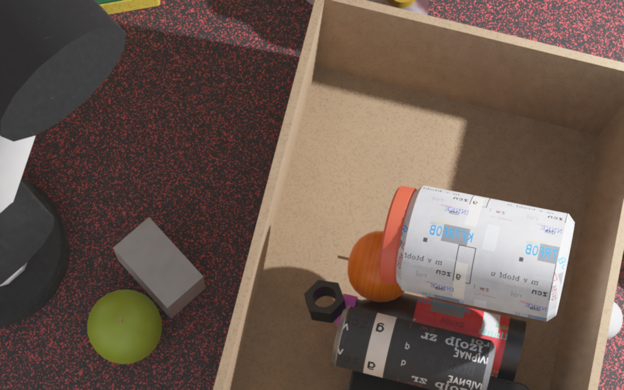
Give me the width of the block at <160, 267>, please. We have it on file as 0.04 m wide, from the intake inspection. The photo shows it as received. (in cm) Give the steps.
Physical size = 4.0 cm (as stated)
No estimate is needed, so the answer is 4.0 cm.
